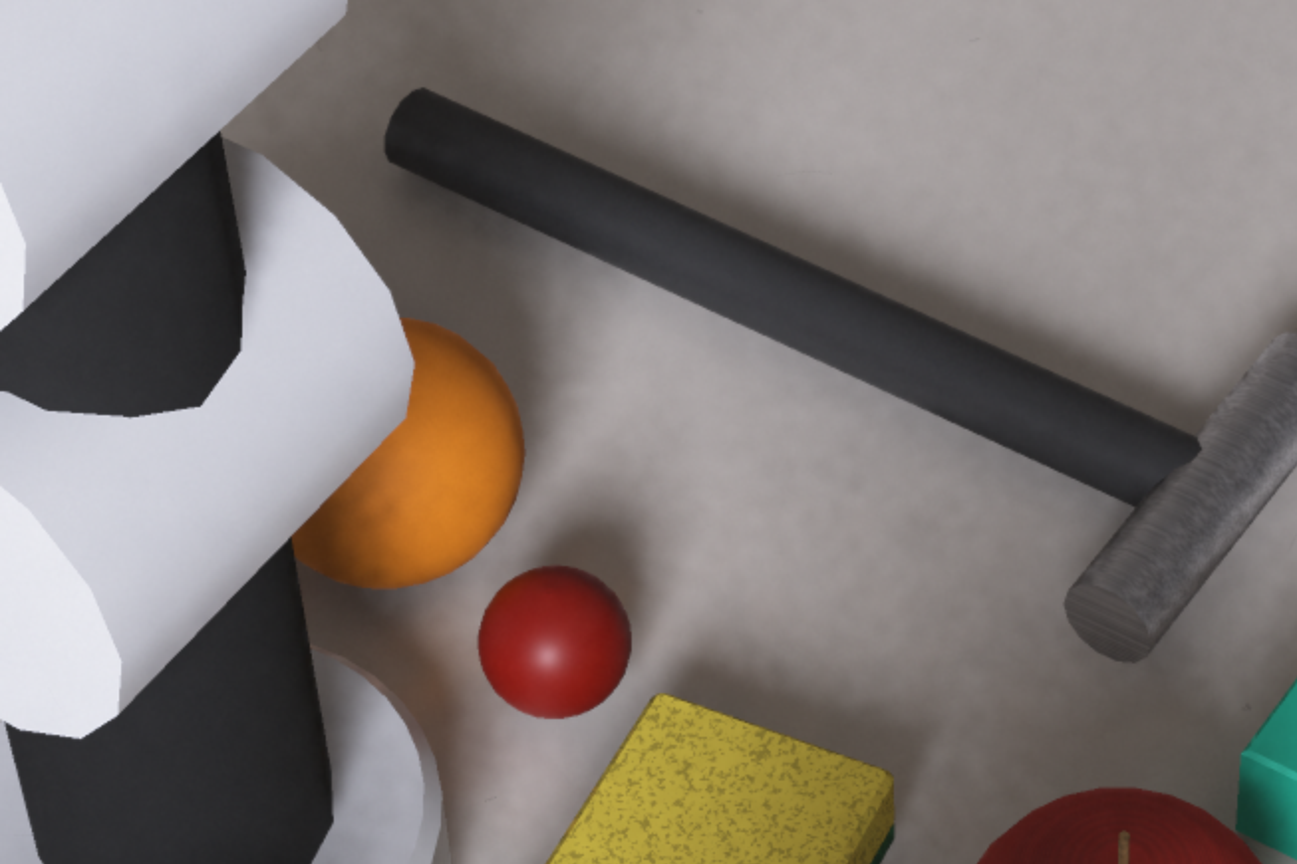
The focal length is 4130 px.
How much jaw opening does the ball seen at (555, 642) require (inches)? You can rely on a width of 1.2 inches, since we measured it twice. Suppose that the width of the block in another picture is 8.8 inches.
1.2 inches
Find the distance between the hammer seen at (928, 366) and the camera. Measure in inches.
35.5 inches
